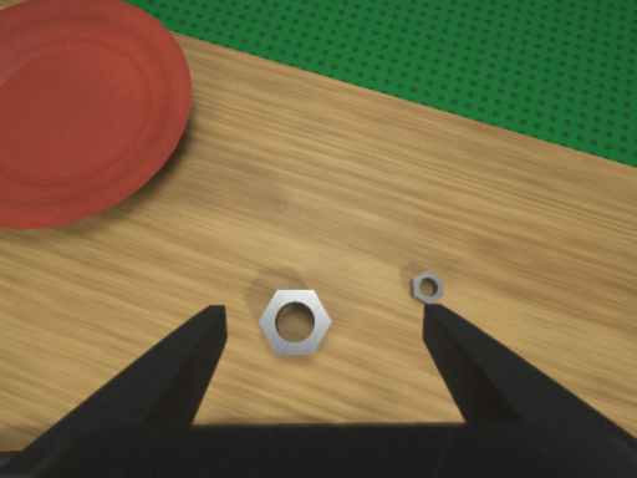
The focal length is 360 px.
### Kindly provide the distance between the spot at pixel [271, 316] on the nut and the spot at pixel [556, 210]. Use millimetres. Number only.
220

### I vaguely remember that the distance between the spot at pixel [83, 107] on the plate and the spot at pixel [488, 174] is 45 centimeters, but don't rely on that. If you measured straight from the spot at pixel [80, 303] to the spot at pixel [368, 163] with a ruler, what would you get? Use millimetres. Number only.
221

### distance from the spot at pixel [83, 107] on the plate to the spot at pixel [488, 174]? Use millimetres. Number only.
311

